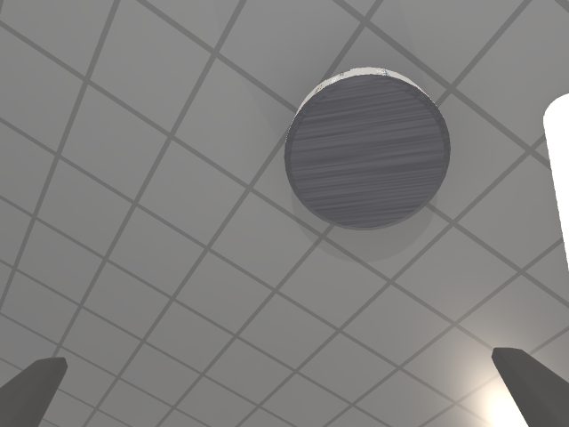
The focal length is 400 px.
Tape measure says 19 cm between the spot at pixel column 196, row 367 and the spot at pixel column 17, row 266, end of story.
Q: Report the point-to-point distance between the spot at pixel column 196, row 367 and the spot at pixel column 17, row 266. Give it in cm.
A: 19 cm
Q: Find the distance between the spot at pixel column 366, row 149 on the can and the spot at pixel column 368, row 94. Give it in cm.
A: ~3.1 cm
